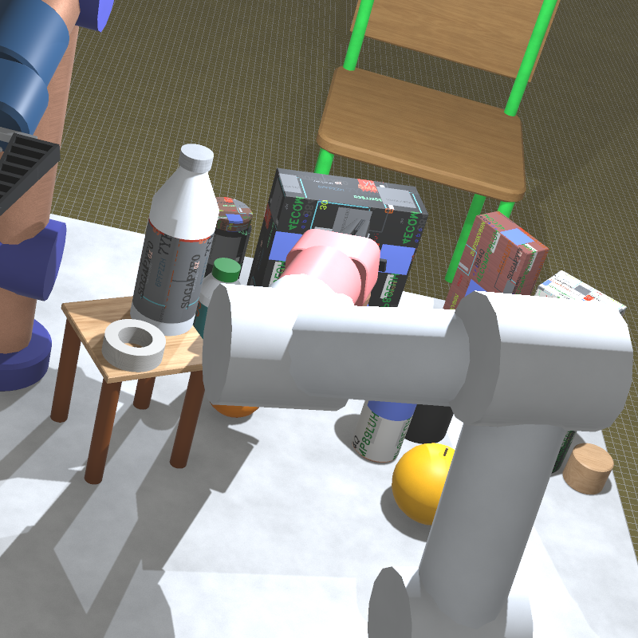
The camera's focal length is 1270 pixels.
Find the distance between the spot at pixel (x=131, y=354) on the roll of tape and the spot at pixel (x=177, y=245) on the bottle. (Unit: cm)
The distance is about 10.8 cm.
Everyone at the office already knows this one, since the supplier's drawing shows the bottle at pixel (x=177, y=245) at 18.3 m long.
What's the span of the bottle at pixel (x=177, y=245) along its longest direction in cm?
Roughly 18.3 cm. The 18.3 m figure must have the wrong number or unit.
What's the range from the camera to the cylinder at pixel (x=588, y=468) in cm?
139.2 cm.
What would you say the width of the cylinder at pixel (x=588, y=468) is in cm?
4.5 cm wide.
